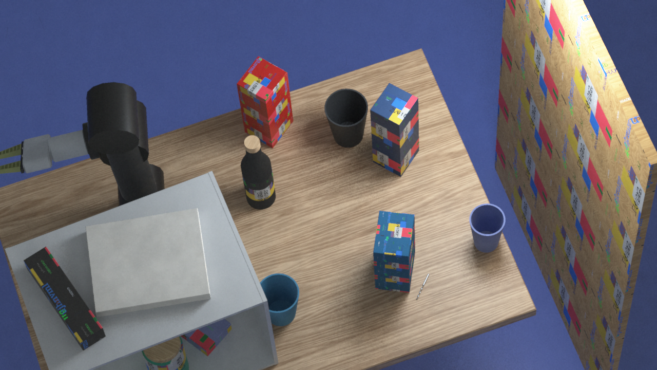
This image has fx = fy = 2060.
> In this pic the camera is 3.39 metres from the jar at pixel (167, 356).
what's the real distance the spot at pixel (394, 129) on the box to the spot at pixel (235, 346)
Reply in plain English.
0.46 metres
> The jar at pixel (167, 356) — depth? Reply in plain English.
The camera is 3.39 metres from the jar at pixel (167, 356).
